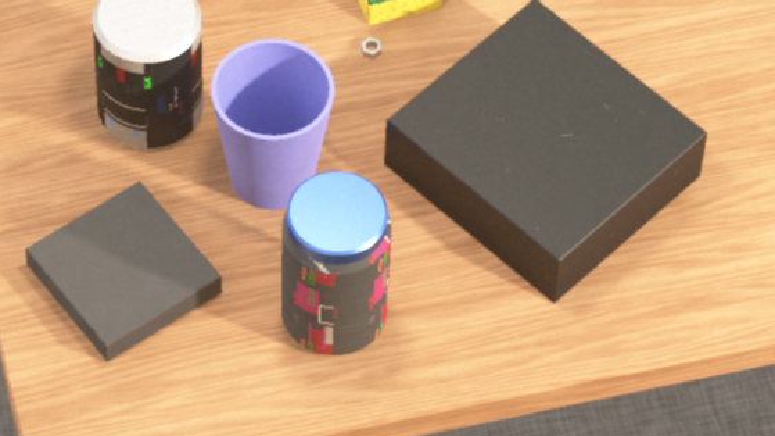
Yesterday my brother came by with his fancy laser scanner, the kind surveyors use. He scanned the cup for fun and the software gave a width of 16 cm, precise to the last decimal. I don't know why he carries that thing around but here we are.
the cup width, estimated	16 cm
